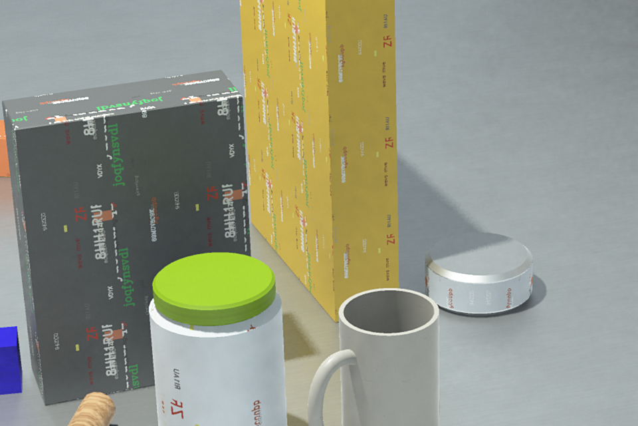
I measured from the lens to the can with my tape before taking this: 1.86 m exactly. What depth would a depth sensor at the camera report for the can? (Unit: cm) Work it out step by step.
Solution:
Depth = 186.0 cm (given)
So the depth is 186.0 cm.
